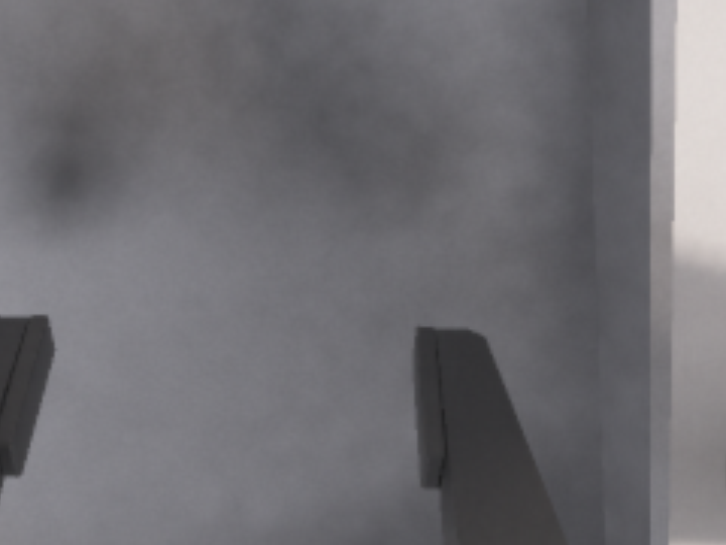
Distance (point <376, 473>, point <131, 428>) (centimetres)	4.2
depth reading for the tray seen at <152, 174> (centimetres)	14.1
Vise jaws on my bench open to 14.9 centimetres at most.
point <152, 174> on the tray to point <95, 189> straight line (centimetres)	0.8
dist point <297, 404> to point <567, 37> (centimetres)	7.1
